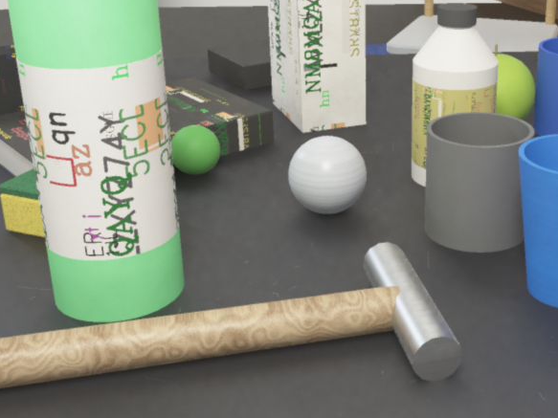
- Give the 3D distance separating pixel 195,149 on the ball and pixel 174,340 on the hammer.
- around 26.1 cm
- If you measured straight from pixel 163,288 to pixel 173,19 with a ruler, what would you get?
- around 448.8 cm
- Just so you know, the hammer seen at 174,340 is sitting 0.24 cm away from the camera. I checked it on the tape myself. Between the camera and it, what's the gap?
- It looks closer to 47.1 cm, so I'd double-check that 0.24 cm.
